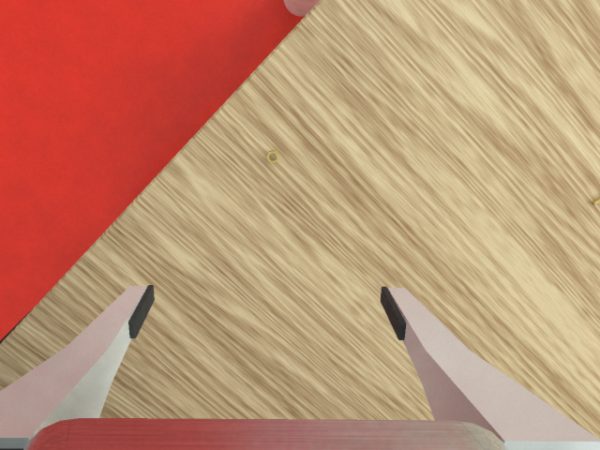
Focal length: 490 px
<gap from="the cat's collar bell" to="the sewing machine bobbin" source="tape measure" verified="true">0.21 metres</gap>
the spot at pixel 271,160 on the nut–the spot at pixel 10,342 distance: 0.308 metres.
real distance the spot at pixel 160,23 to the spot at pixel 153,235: 0.931 metres.
